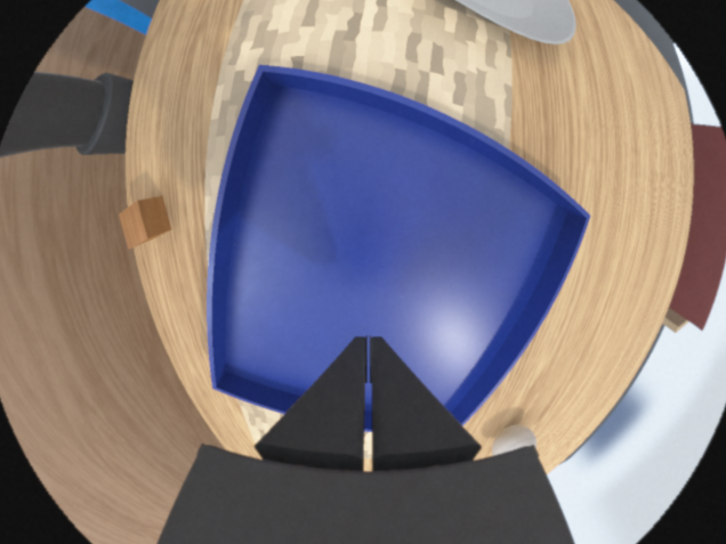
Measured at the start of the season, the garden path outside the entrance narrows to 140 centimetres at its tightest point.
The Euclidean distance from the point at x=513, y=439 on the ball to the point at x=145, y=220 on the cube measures 47 centimetres.
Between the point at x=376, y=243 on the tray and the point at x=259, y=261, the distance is 8.4 centimetres.
